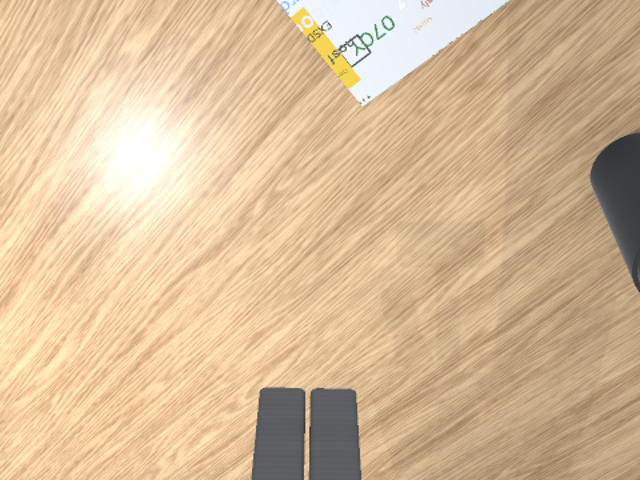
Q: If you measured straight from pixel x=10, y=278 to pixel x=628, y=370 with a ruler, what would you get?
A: Roughly 52 cm
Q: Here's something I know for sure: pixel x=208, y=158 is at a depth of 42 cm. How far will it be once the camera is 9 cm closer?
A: 33 cm
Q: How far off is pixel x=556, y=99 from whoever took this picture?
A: Roughly 40 cm
